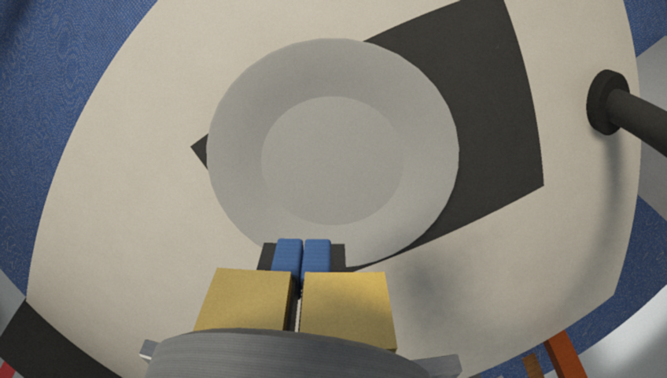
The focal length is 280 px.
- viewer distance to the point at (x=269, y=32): 9.1 inches
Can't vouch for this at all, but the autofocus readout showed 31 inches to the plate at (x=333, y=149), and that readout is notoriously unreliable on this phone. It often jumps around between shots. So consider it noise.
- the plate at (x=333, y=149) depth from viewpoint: 11.4 inches
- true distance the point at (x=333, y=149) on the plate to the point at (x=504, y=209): 9.7 inches
